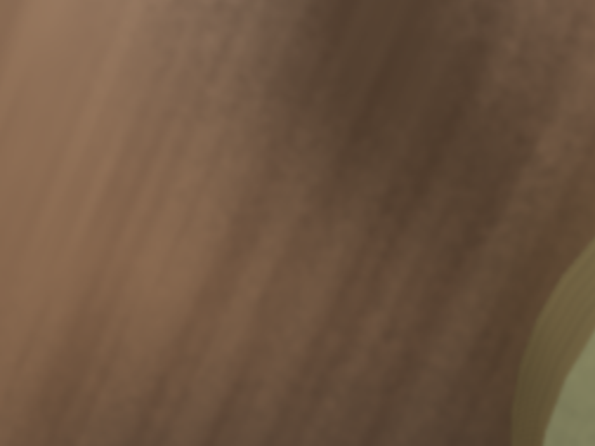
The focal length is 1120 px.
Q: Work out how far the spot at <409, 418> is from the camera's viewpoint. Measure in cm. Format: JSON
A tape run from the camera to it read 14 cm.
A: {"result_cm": 14}
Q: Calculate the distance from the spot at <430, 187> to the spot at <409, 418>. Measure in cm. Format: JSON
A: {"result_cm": 2.9}
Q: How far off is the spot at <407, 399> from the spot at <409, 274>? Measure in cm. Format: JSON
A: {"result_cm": 1.6}
